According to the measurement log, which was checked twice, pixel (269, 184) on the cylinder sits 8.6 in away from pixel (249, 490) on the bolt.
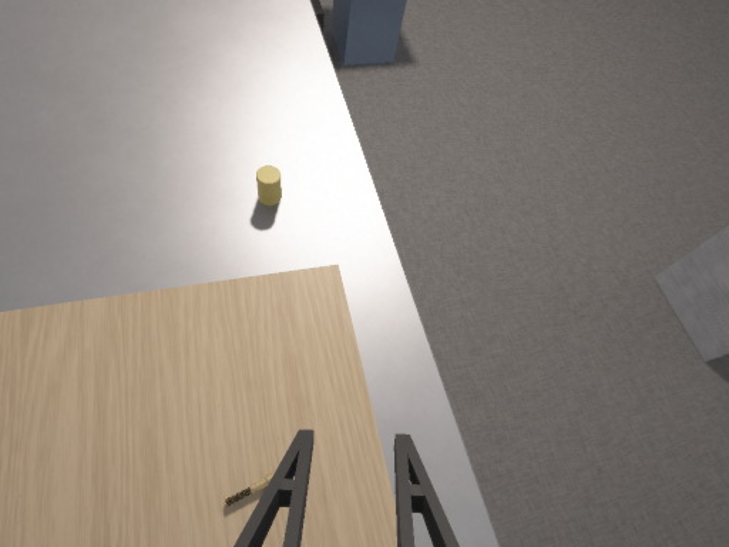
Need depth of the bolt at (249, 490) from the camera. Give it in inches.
11.4
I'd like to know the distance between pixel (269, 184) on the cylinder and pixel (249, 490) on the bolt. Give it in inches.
8.6
